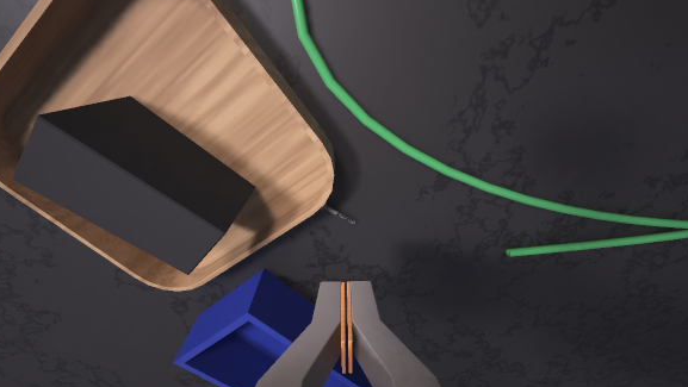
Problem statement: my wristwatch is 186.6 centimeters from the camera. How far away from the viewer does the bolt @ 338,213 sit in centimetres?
18.2
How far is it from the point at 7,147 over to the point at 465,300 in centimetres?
32.5
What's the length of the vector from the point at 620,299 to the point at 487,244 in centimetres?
14.2
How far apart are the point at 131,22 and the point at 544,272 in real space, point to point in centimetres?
30.9
